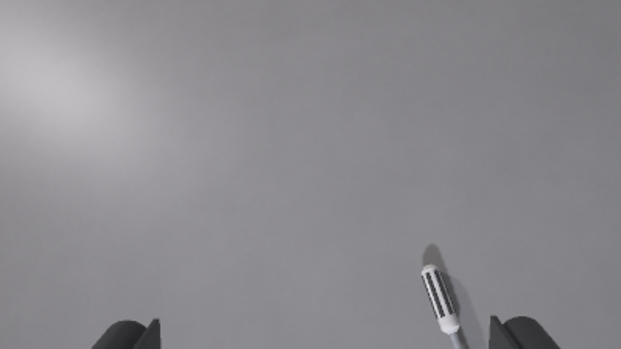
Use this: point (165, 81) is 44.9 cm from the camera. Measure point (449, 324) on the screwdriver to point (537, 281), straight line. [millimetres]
65
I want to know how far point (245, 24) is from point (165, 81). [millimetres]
98
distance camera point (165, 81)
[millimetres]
449
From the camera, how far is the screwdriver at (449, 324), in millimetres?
284
